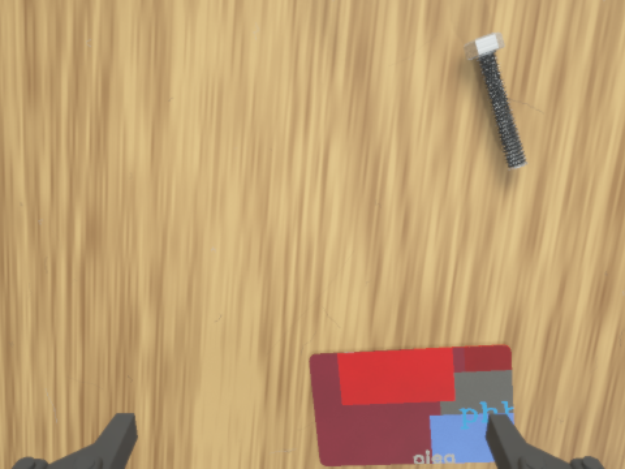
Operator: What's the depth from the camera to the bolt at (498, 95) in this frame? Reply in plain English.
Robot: I'd estimate 8in.
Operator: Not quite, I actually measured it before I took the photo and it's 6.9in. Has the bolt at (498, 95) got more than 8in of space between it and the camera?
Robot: no
